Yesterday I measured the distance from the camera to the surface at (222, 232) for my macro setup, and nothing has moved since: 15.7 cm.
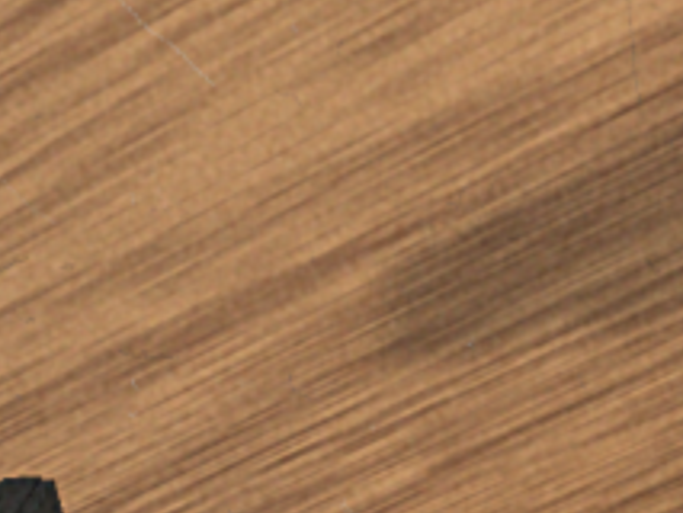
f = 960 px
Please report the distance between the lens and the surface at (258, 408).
16.8 cm from the camera.

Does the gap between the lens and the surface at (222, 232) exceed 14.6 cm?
yes

